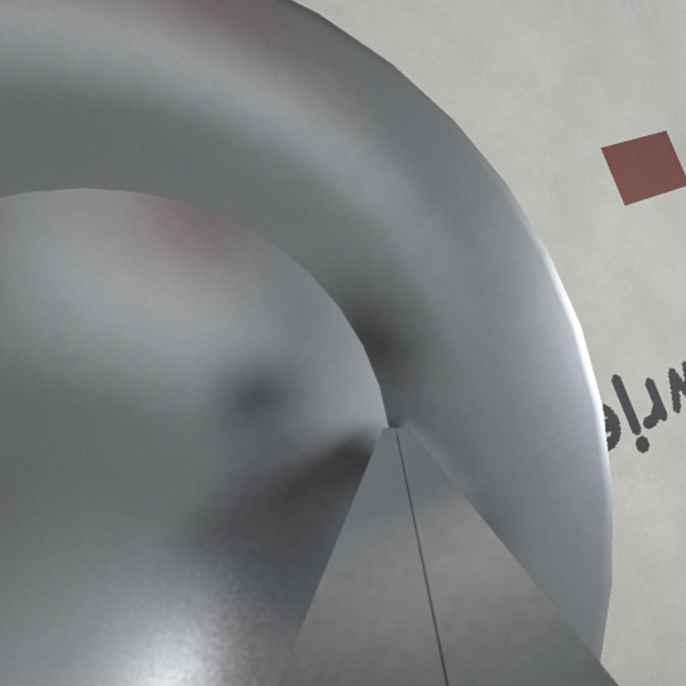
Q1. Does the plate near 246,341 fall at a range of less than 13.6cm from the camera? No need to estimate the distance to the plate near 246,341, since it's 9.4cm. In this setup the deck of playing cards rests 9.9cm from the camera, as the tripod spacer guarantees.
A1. yes

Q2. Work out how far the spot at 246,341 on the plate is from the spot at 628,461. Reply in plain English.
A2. Straight line: 12.6cm.

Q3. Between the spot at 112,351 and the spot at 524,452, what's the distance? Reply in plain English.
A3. It comes to 10.5cm.

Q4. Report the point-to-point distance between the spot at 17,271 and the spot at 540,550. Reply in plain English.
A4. I get 14.1cm.

